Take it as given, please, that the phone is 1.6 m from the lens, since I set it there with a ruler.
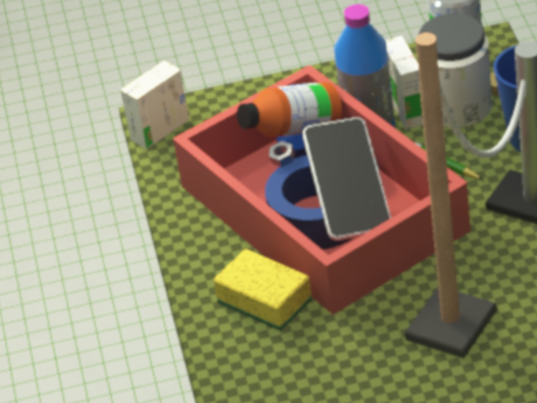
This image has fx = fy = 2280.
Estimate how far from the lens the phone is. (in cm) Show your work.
Depth = 160.0 cm (given)
So the depth is 160.0 cm.
